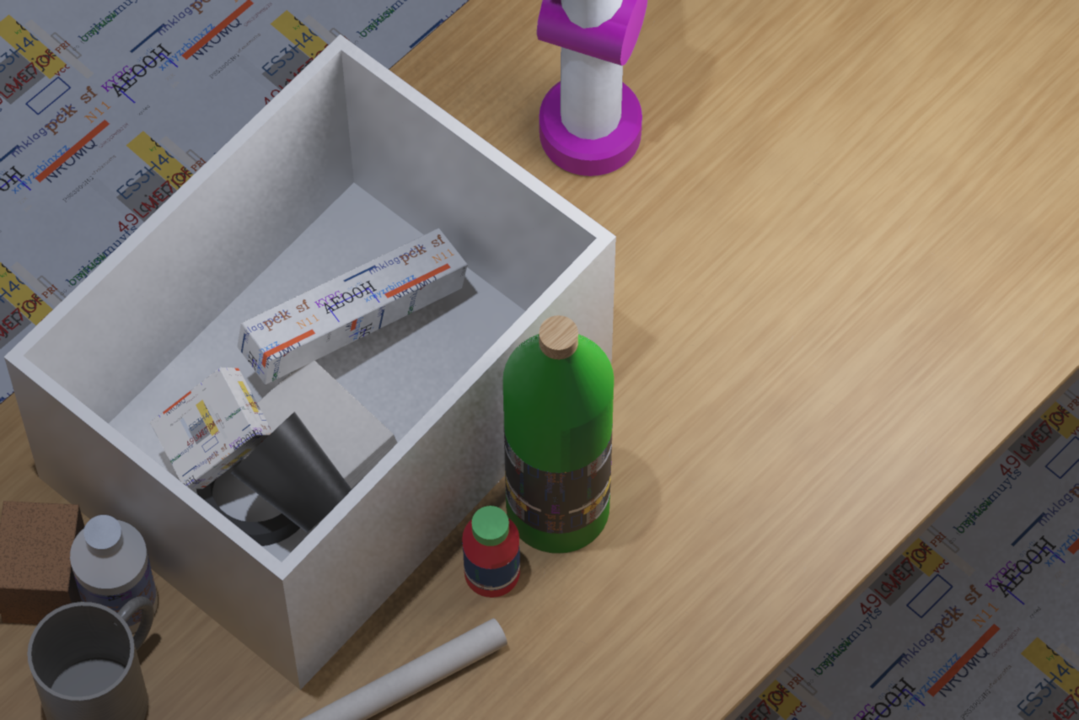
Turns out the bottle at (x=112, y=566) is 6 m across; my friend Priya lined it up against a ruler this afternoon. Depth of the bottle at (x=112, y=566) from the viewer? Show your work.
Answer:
6 m can't be right, so I'll go by the picture.
Real size ≈ 6.1 cm
Endpoints: (75, 576), (148, 559)
Apparent size = sqrt((148 - 75)^2 + (576 - 559)^2) = 75 px
Focal length ≈ 3570 px
Distance from the camera = focal length * real size / apparent size = 3570 * 6.1 / 75 = 290.4 cm
